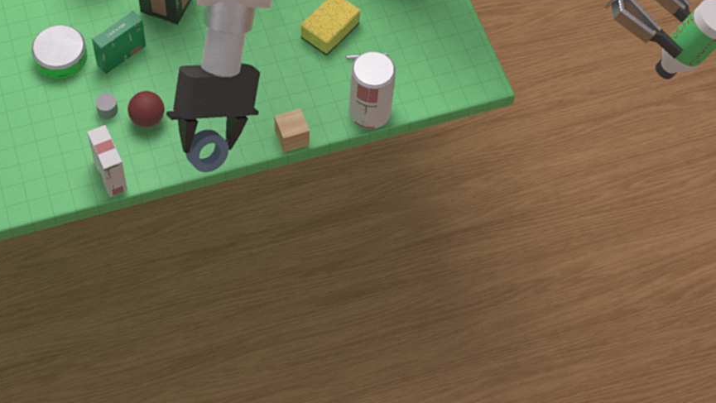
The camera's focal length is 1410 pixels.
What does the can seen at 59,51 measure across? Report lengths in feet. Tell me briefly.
The can seen at 59,51: about 0.3 ft.
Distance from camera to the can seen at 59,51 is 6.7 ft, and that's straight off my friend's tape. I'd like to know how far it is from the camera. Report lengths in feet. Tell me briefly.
Depth: 6.7 ft.
